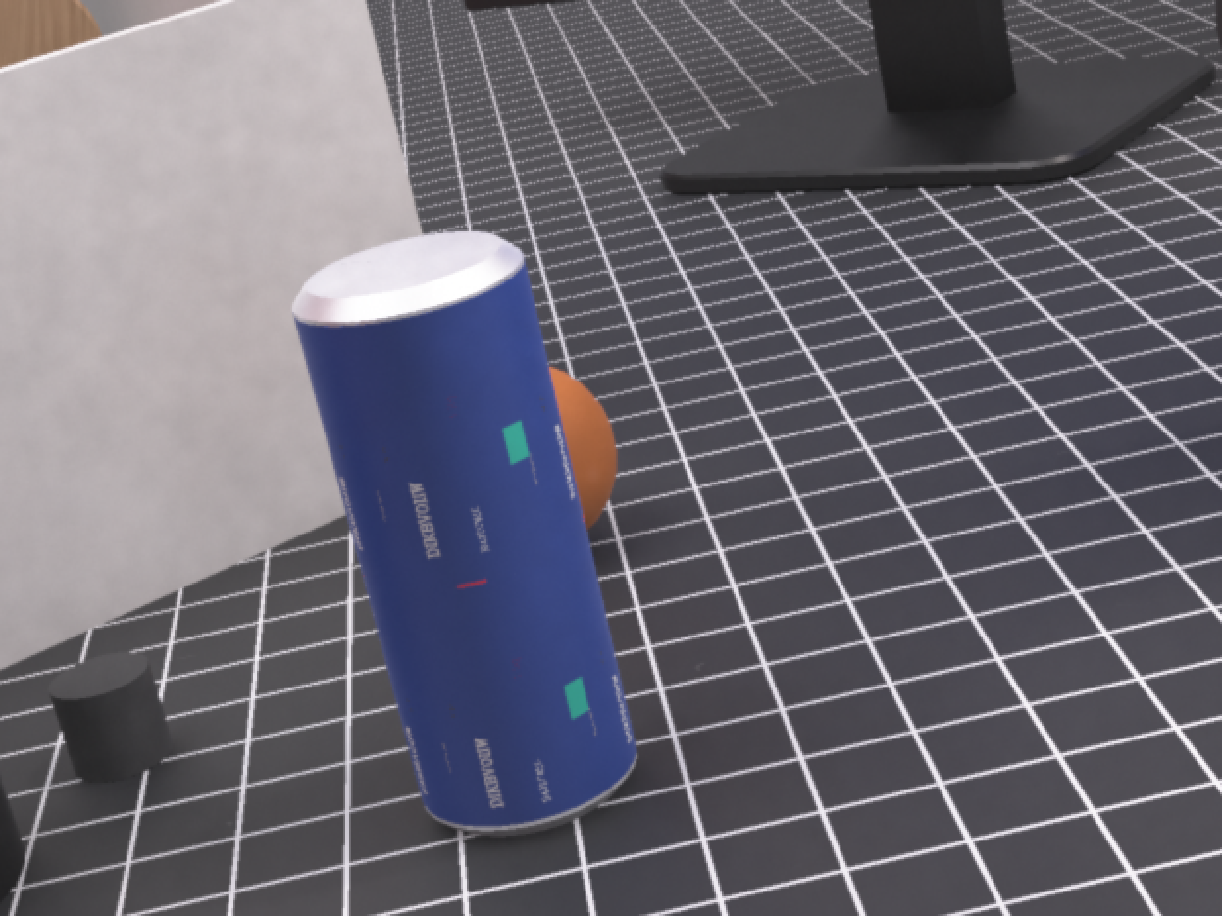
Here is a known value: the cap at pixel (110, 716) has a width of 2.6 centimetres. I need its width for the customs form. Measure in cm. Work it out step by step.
Actual size = 2.6 cm (as stated)
No estimate is needed, so the answer is 2.6 cm.
